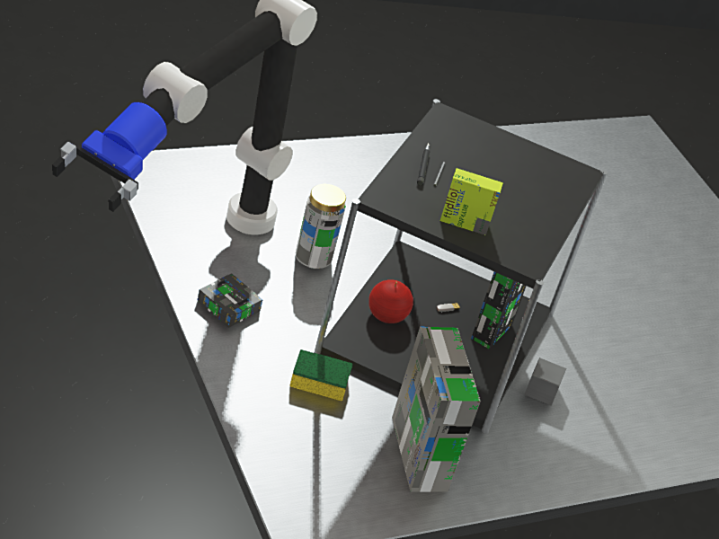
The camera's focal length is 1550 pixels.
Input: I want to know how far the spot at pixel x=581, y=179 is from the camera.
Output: The spot at pixel x=581, y=179 sits about 2.56 meters away.
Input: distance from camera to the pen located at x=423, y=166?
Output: Its depth is about 2.48 meters.
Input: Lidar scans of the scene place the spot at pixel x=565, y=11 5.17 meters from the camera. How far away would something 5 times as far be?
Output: It works out to 25.85 meters.
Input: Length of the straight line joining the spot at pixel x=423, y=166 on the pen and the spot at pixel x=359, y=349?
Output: Straight line: 0.34 meters.
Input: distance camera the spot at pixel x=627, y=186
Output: The depth is 3.16 meters.
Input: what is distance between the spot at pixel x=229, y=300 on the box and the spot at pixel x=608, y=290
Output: Straight line: 0.74 meters.
